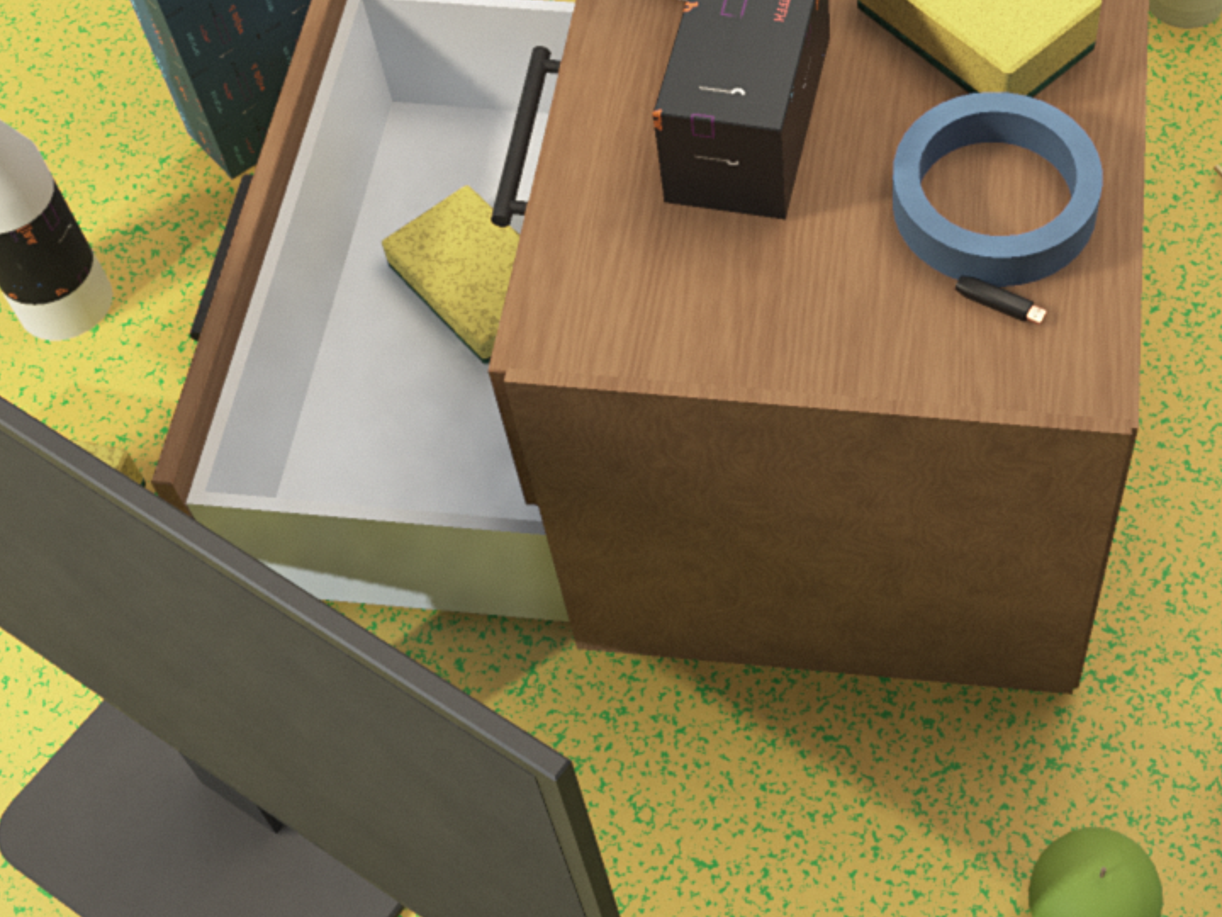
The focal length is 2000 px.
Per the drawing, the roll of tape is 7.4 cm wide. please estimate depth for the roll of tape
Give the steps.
Actual size ≈ 7.4 cm (as stated)
Edges: (892, 171), (1097, 205)
Size in the image = √((1097 - 892)² + (205 - 171)²) = 208 px
Distance = focal length · actual size / size in the image = 2000 · 7.4 / 208 = 71.2 cm
